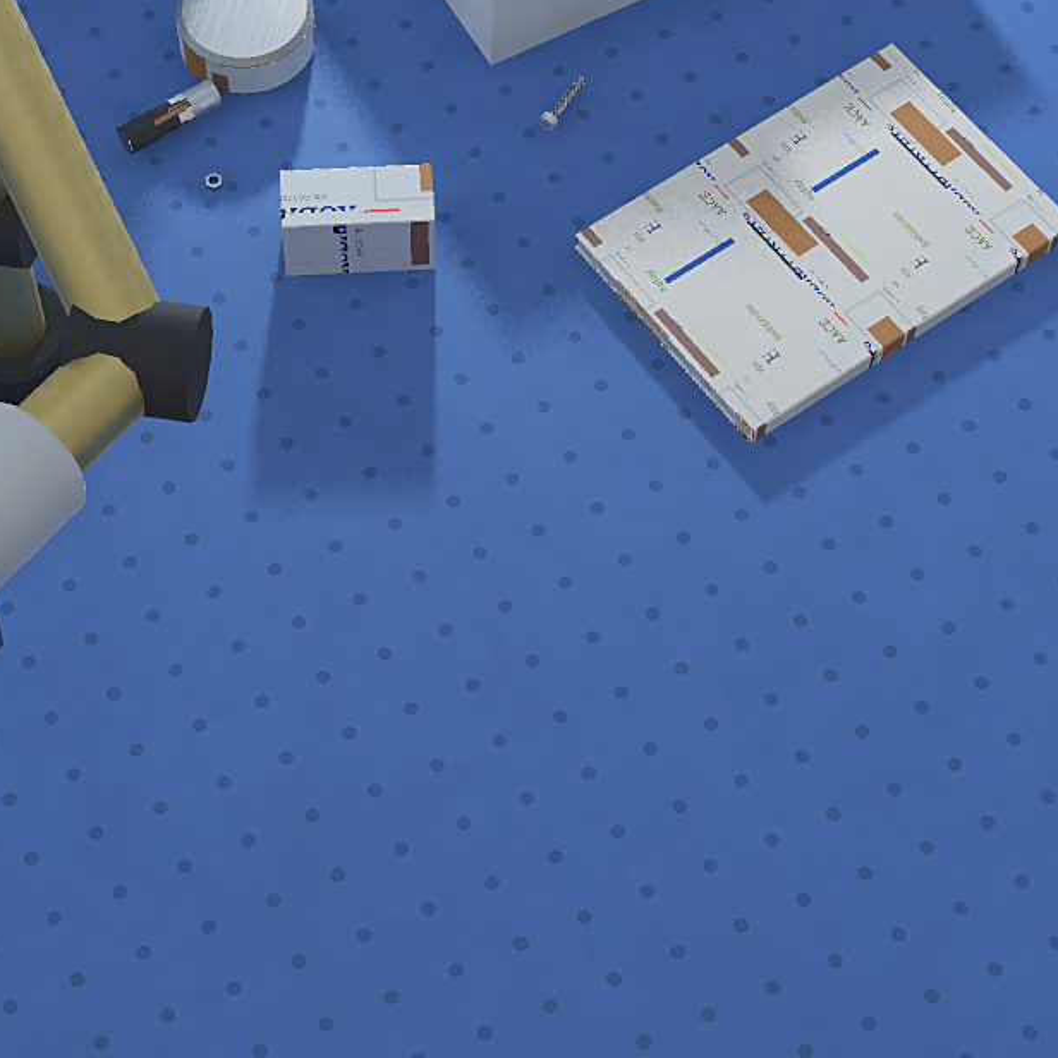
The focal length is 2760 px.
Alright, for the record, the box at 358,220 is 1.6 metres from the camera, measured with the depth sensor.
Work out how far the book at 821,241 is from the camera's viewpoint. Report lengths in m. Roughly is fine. about 1.6 metres
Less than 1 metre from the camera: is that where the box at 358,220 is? no
